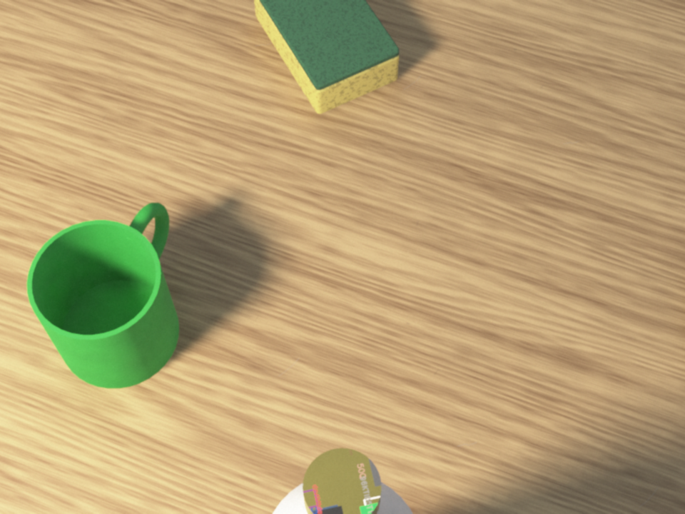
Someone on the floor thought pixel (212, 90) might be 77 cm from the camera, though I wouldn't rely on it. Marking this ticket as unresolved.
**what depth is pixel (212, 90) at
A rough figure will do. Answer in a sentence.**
The depth is 87 cm.

